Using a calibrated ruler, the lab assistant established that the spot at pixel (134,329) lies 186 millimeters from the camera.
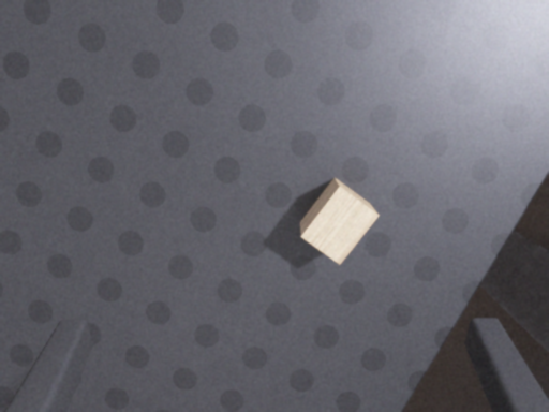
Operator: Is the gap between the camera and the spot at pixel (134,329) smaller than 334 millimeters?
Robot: yes
